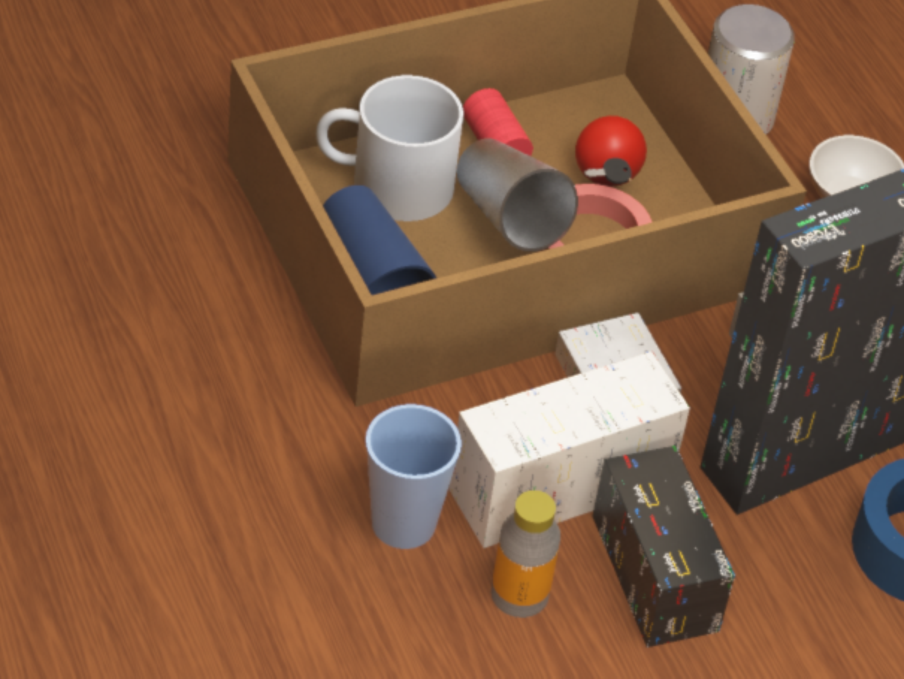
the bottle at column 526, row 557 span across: 0.04 metres
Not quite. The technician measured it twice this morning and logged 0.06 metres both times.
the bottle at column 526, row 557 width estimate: 0.06 metres
